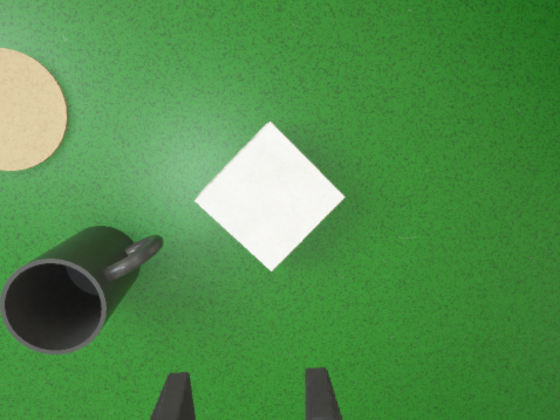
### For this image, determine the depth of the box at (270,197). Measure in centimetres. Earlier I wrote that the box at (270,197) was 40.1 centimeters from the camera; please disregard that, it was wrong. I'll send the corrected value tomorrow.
about 33.7 centimeters

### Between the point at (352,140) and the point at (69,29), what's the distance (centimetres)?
about 25.1 centimeters

